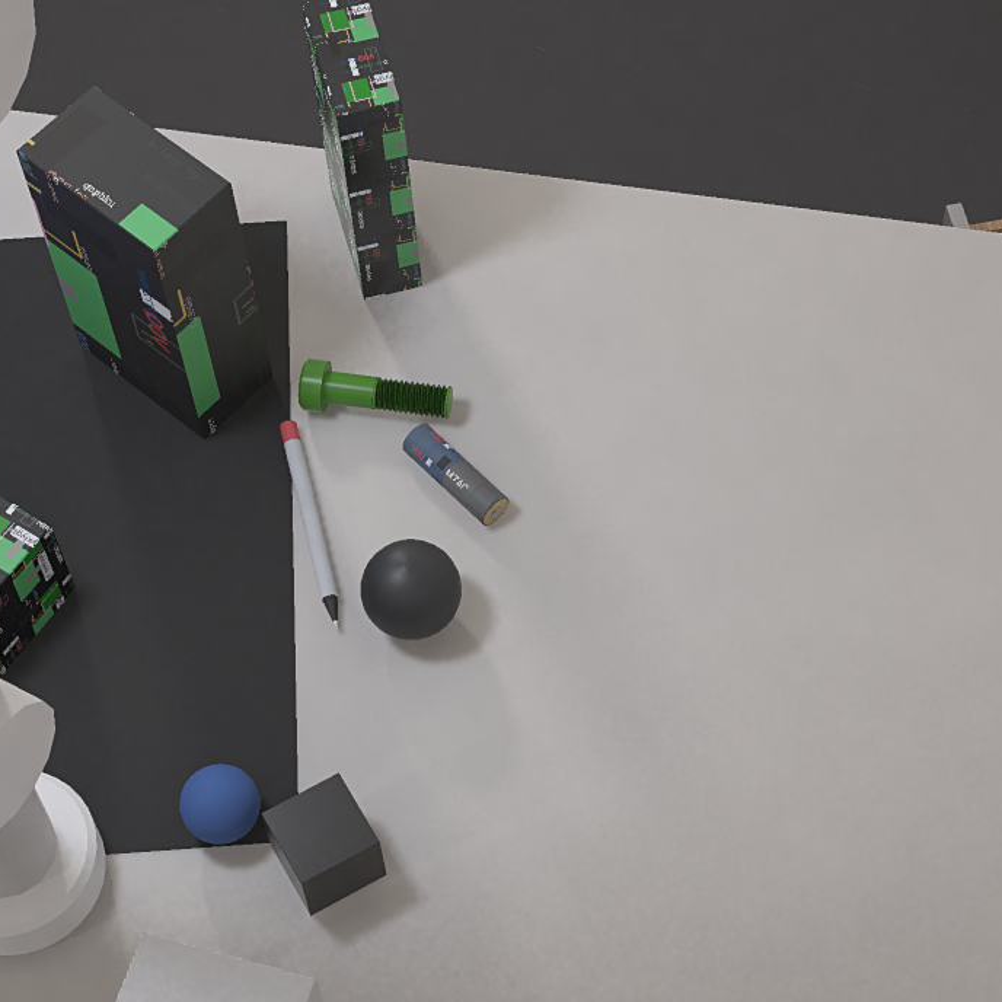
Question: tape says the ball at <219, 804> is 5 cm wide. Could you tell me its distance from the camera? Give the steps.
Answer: Actual span = 5.0 cm (from the question)
Edges: (183, 816), (256, 791)
Span in pixels = sqrt((256 - 183)^2 + (816 - 791)^2) = 77 px
Focal length ≈ 2520 px
Distance = focal length * actual span / span in pixels = 2520 * 5.0 / 77 = 163.6 cm
